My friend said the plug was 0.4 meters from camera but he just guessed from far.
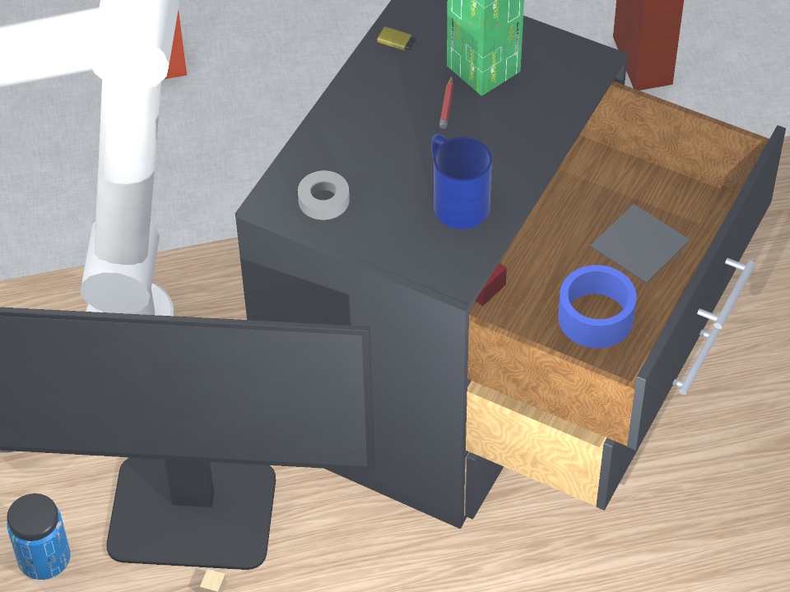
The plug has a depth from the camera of 2.85 meters.
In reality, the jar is 0.07 meters wide.
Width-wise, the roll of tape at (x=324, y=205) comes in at 0.06 meters.
